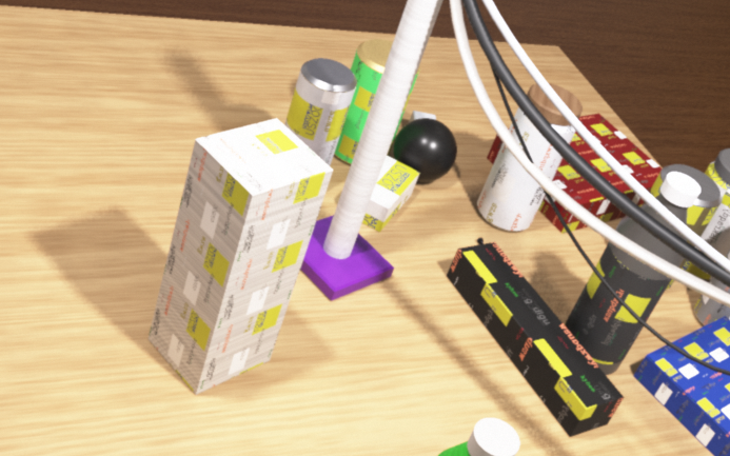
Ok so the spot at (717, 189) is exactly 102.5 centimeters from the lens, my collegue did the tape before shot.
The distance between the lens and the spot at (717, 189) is 102.5 centimeters.
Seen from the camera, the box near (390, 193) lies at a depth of 102.2 centimeters.
